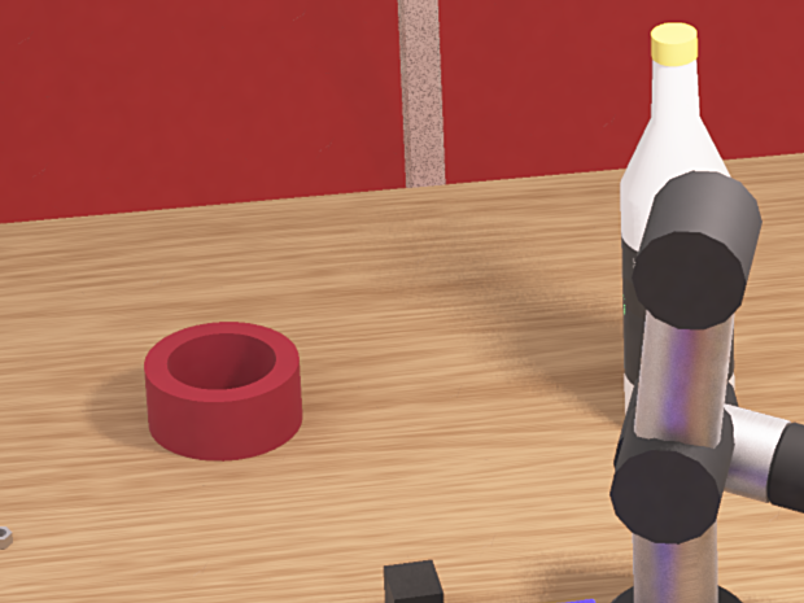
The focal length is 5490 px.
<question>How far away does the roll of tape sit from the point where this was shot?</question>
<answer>About 3.78 m.</answer>
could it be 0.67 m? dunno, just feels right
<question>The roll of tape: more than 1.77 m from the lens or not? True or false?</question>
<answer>True.</answer>
